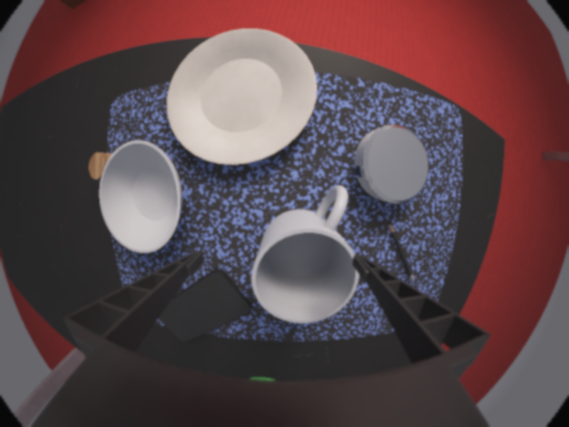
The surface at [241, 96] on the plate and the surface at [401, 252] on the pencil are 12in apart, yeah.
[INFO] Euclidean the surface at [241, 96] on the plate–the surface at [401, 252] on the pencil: 12in.
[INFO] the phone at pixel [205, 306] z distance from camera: 11in.
